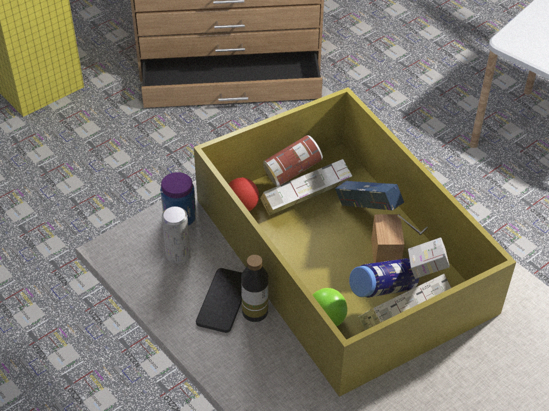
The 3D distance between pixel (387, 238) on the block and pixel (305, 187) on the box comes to 0.25 m.
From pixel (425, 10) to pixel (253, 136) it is 2.1 m.
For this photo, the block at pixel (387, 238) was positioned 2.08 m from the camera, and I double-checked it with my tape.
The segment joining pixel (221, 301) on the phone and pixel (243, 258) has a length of 0.12 m.
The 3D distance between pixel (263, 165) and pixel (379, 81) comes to 1.66 m.
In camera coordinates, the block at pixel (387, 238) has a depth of 2.08 m.
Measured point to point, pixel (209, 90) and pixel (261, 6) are 0.36 m apart.
